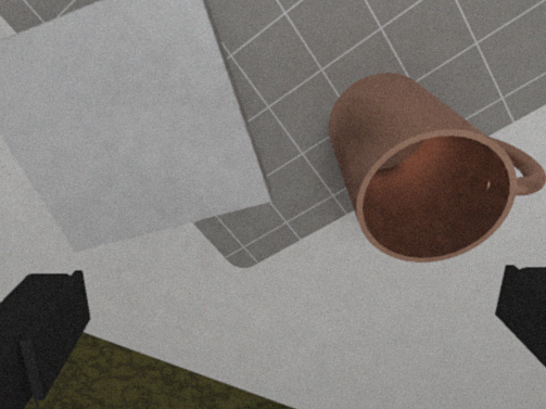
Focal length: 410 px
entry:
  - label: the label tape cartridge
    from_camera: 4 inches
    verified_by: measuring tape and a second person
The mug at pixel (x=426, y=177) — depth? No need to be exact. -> 11 inches
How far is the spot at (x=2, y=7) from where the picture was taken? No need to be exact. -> 10 inches
